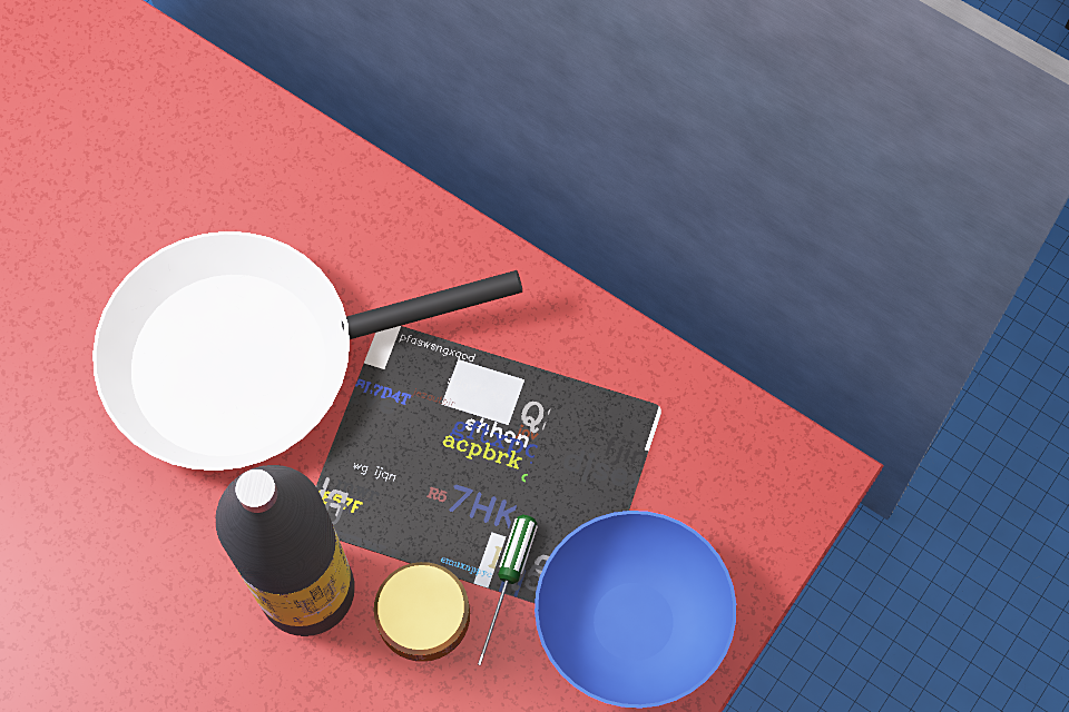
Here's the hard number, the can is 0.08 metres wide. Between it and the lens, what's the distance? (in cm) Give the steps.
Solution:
Physical size ≈ 8.0 cm (given)
Endpoints: (374, 611), (469, 611)
Apparent size = 469 − 374 = 95 px
Focal length ≈ 1910 px
Depth = focal length × physical size ÷ apparent size = 1910 × 8.0 ÷ 95 = 160.8 cm
